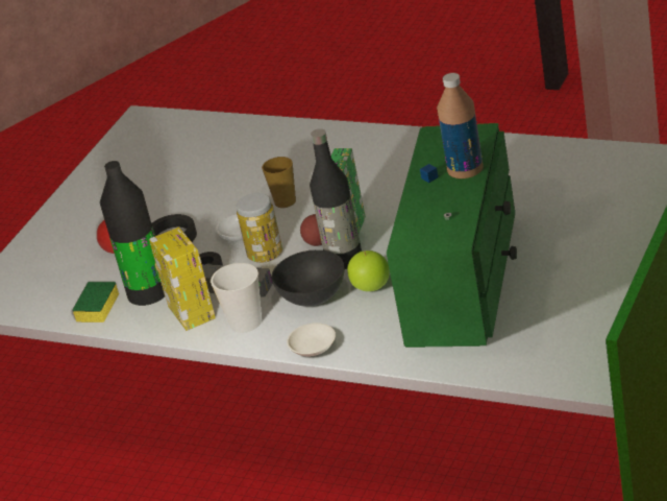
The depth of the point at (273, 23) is 671 cm.
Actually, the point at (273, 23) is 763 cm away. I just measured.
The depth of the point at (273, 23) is 763 cm.
